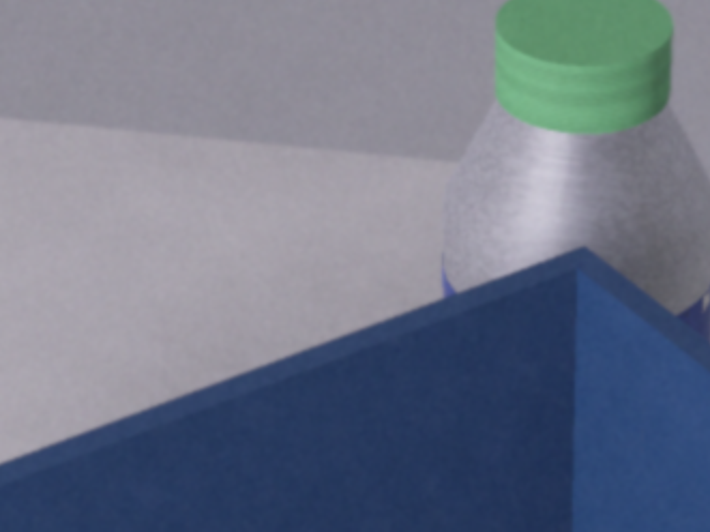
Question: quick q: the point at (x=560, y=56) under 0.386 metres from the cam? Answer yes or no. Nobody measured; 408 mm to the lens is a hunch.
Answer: no

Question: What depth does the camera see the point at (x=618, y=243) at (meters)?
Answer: around 0.514 metres

